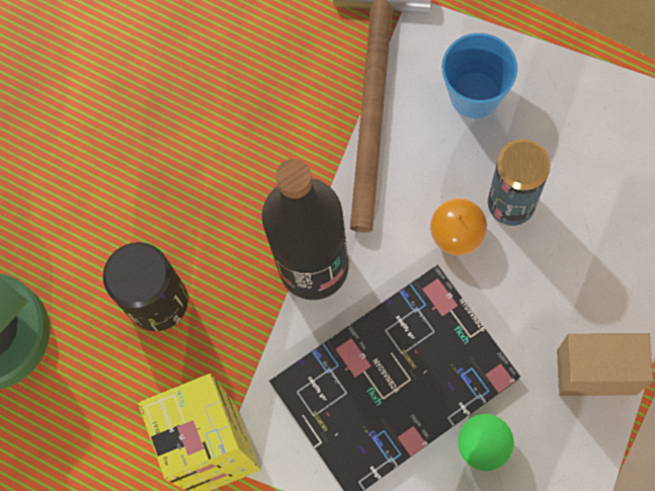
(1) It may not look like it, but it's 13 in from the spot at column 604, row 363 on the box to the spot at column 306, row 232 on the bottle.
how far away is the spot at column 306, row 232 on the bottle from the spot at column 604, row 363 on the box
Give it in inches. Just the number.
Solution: 13
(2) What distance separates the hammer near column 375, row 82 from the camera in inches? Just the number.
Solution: 54.1
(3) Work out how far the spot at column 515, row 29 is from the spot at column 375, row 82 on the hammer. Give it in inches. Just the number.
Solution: 7.1
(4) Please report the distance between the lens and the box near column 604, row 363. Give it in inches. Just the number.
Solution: 47.8
